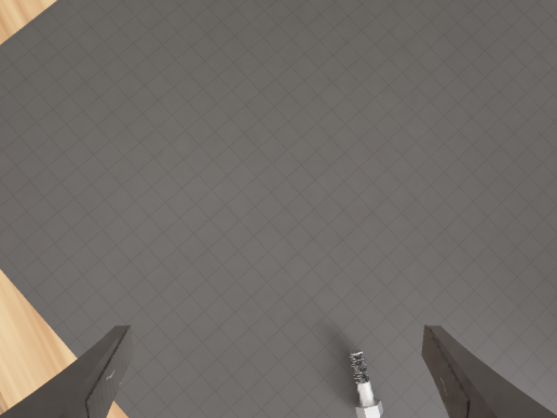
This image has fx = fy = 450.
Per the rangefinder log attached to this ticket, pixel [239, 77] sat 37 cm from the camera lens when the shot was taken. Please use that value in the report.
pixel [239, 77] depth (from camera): 37 cm
